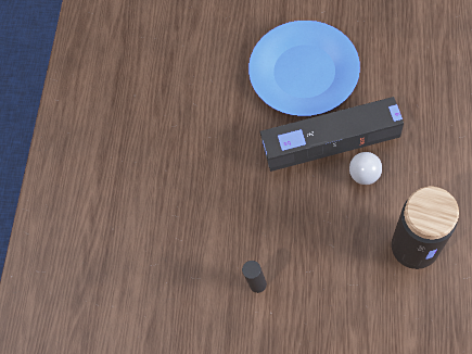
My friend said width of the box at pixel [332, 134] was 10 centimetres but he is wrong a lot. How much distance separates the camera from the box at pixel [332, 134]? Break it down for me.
Real size ≈ 5.3 cm
Edge pixels: (328, 114), (338, 153)
Size in pixels = sqrt((338 - 328)^2 + (153 - 114)^2) = 40 px
Focal length ≈ 590 px
Depth = focal length * real size / size in pixels = 590 * 5.3 / 40 = 78.2 cm
